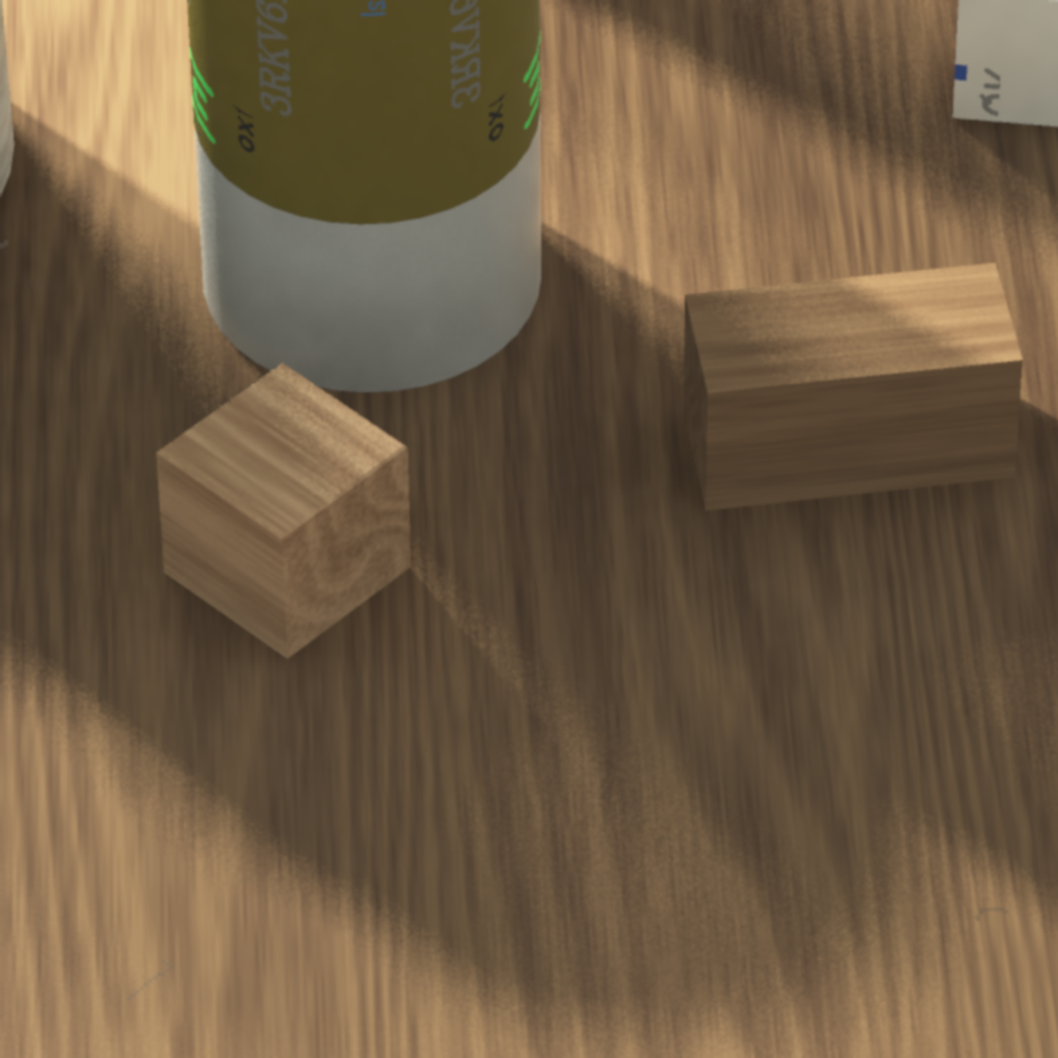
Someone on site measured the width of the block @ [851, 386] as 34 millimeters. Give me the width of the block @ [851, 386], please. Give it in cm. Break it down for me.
Physical size = 3.4 cm, as given
There's nothing to calculate: the width is 3.4 cm.
